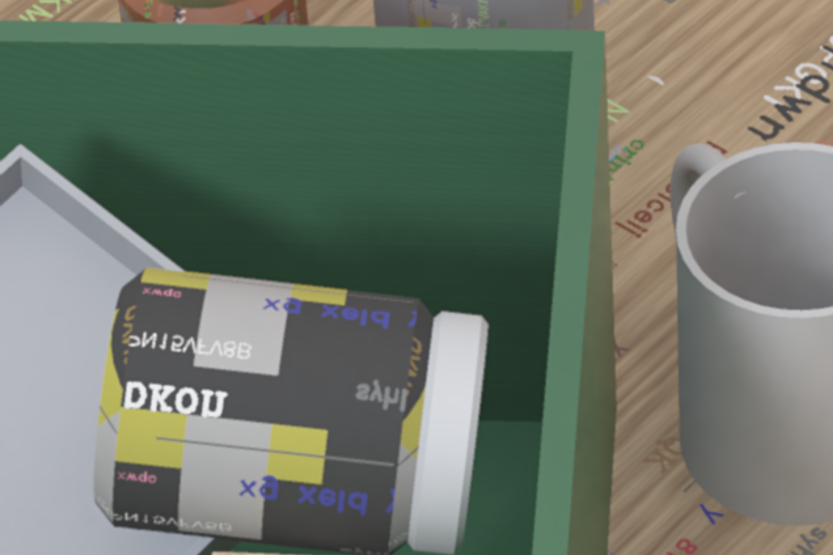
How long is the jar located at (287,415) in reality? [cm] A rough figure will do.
10
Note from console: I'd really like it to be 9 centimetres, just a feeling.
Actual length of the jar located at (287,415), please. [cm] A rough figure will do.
10
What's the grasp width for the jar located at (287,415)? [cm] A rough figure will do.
7
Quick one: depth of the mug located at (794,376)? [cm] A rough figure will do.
129
